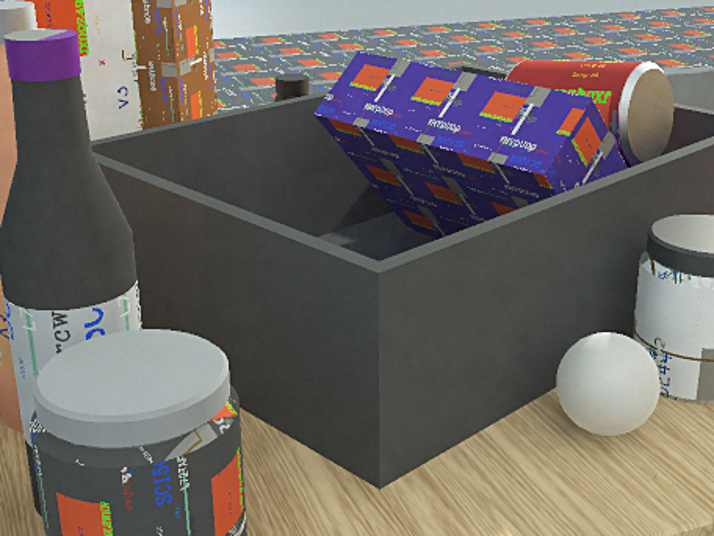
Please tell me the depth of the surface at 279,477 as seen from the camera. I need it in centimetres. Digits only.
54.6
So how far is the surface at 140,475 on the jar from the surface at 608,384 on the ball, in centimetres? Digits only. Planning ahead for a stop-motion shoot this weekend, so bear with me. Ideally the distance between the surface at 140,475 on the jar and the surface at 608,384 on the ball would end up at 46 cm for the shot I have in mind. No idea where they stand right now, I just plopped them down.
25.7
